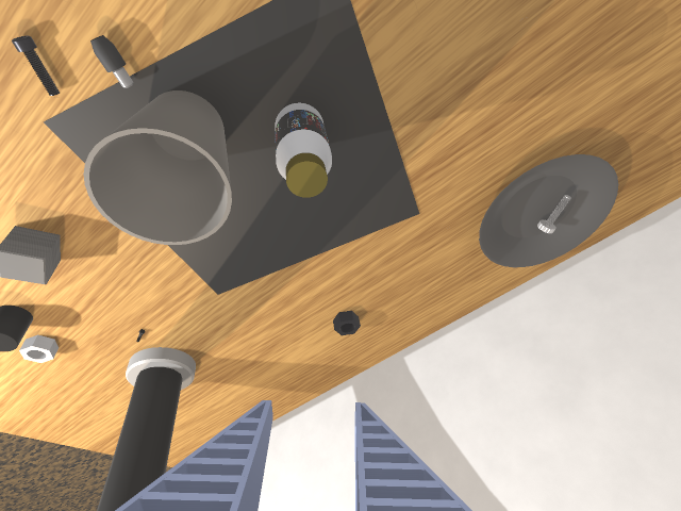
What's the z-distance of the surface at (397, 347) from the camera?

60.6cm

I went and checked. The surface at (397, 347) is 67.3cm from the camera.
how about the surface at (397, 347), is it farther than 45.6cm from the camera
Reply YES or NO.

YES

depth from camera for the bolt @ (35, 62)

30.3cm

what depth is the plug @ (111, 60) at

30.3cm

